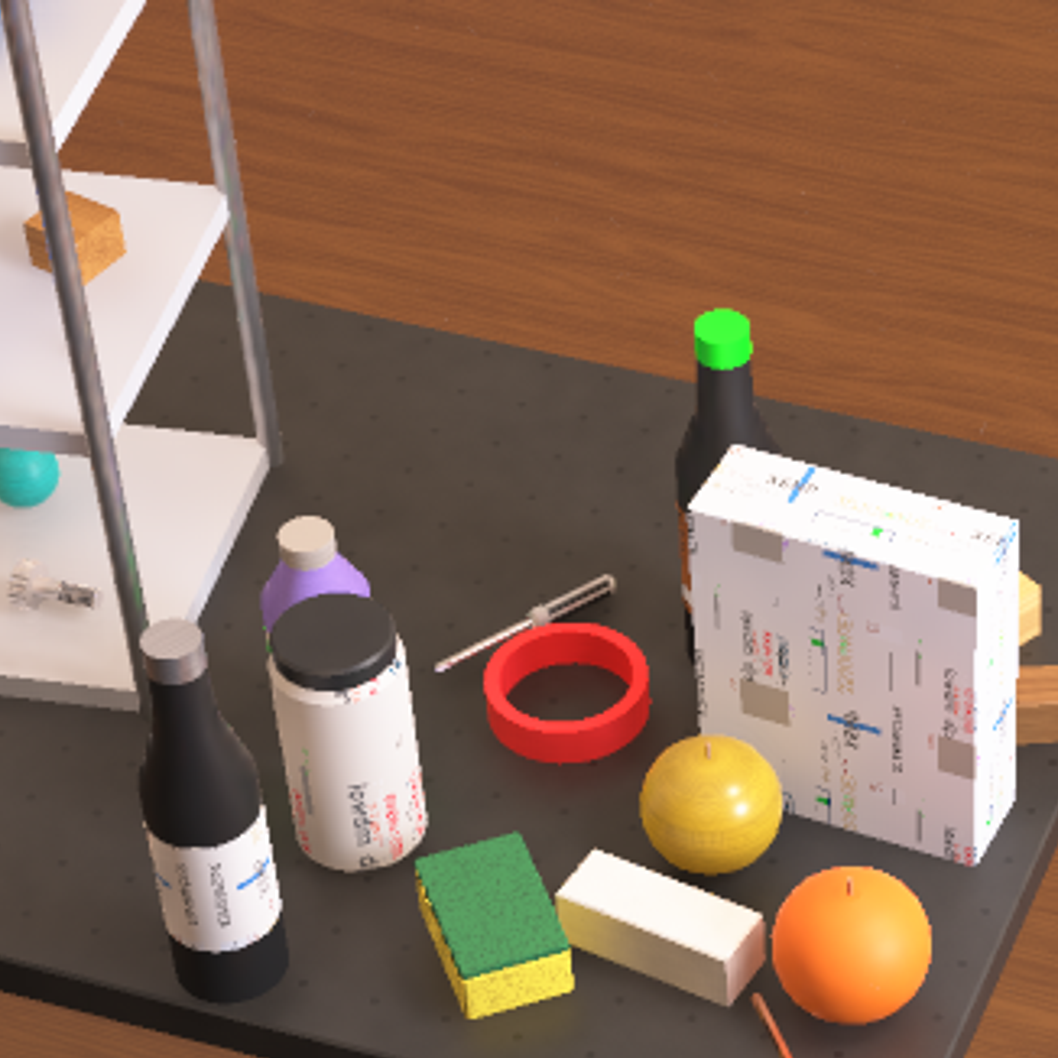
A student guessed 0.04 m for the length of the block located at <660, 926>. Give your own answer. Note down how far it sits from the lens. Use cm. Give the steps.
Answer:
True size ≈ 11.2 cm
Opposite edges: (562, 888), (758, 966)
Apparent size = √((758 - 562)² + (966 - 888)²) = 211 px
Focal length ≈ 3860 px
Depth = focal length × true size / apparent size = 3860 × 11.2 / 211 = 204.9 cm
